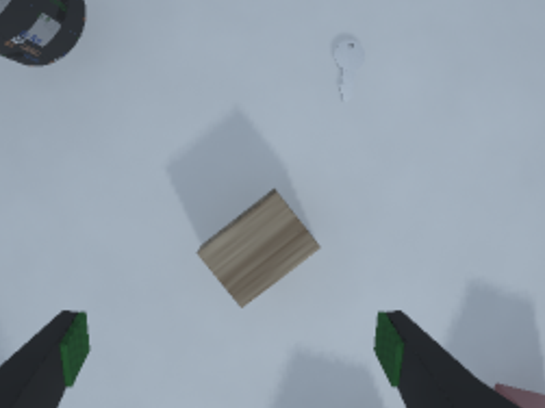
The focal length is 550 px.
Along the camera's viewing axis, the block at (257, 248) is 31.8 cm out.
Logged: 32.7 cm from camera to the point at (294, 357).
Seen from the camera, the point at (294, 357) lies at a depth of 32.7 cm.
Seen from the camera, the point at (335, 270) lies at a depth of 32.3 cm.
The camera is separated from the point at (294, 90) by 31.3 cm.
